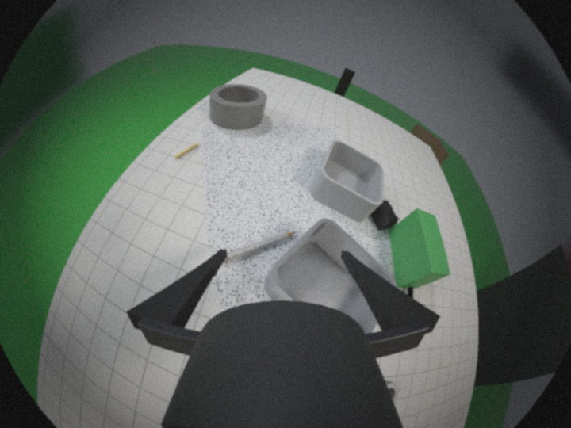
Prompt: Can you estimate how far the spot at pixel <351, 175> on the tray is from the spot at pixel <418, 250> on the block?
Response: 6.7 inches

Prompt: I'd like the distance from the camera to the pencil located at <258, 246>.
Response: 8.1 inches

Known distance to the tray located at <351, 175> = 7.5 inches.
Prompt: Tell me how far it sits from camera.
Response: 7.5 inches

